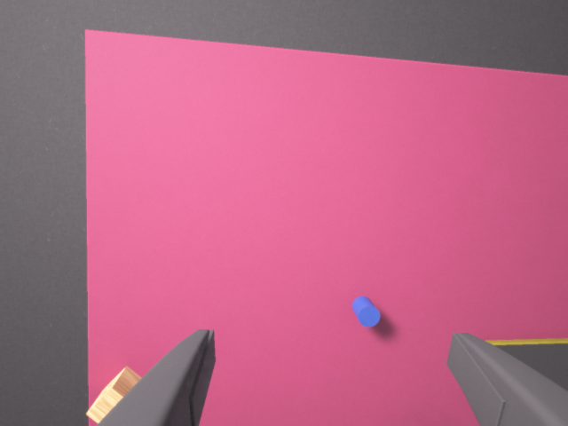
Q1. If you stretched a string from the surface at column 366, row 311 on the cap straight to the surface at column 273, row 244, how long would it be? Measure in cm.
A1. about 11cm

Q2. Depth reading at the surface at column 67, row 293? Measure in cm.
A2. about 110cm

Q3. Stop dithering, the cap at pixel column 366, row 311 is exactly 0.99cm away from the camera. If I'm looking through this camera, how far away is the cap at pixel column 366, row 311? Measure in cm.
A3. I think there's been a mix-up: it looks like 33cm, not 0.99cm.

